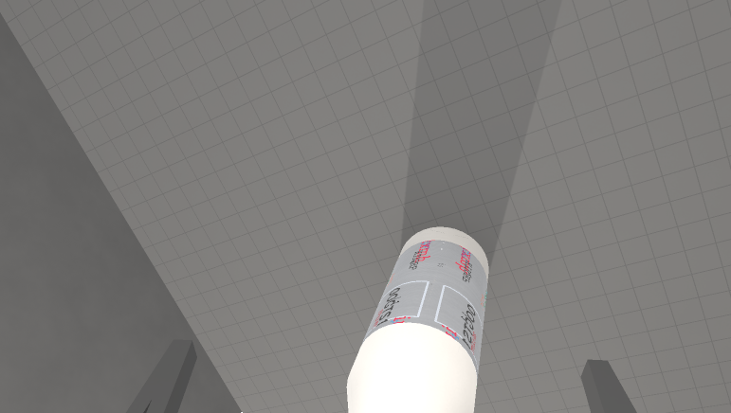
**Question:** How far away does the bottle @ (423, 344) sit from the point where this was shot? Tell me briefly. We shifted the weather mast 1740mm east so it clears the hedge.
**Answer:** Seen from the camera, the bottle @ (423, 344) lies at a depth of 186mm.

